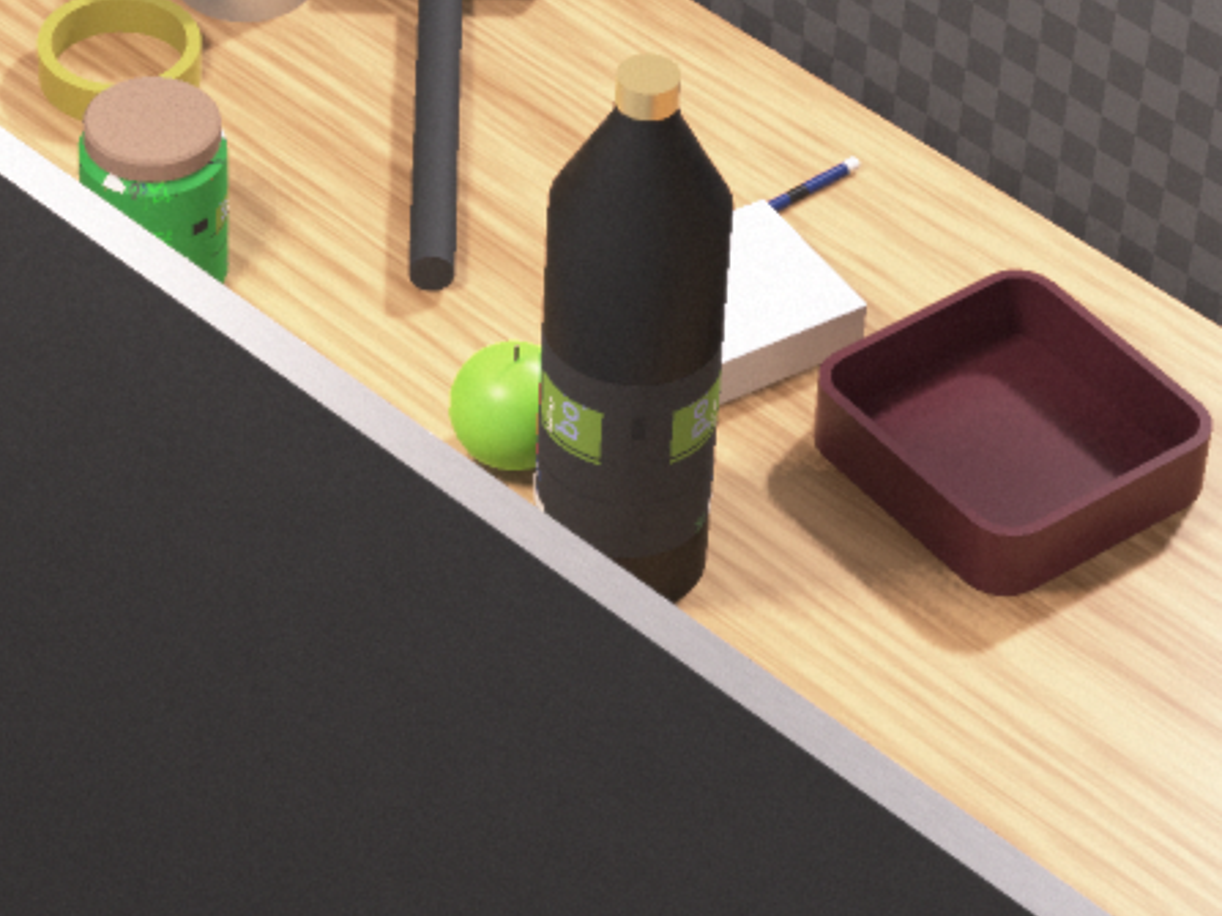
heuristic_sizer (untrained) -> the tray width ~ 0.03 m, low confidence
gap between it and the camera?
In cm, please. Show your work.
Real size ≈ 16.8 cm
Endpoints: (892, 322), (1131, 535)
Size in the image = √((1131 − 892)² + (535 − 322)²) = 320 px
Focal length ≈ 4970 px
Depth = focal length × real size ÷ size in the image = 4970 × 16.8 ÷ 320 = 260.9 cm
